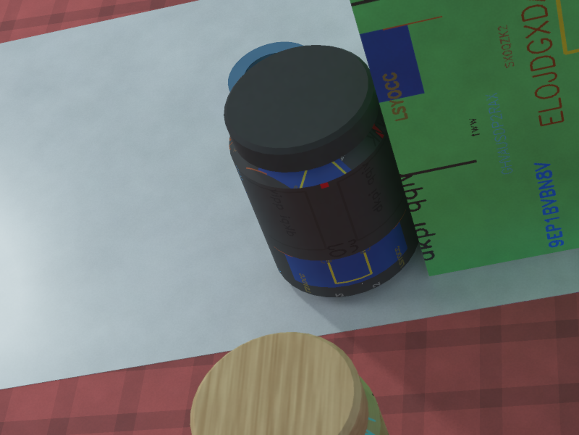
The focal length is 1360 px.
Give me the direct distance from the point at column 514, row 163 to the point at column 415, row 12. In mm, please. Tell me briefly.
Straight line: 96 millimeters.
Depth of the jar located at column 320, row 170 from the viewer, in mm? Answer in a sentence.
It's roughly 579 millimeters from the lens.
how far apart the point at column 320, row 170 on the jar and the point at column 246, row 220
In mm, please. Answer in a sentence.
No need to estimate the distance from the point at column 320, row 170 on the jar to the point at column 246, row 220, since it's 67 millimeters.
I get 67 millimeters.
